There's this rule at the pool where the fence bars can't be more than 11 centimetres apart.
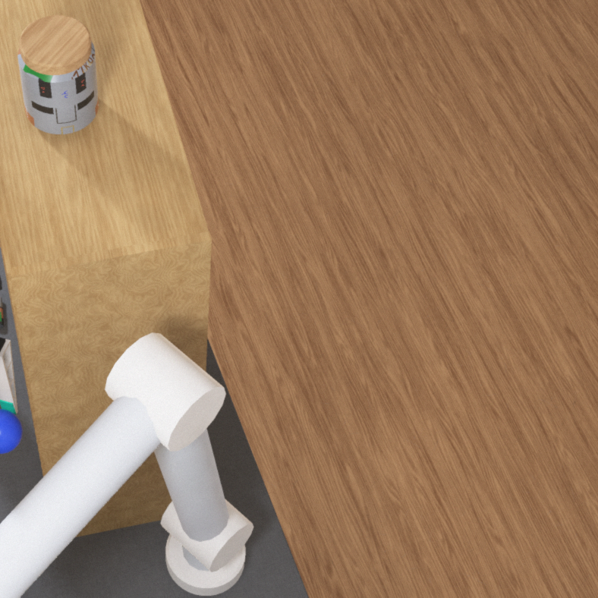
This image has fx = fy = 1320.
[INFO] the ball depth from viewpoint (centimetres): 155
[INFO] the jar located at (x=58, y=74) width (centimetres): 7
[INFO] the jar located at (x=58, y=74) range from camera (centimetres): 129
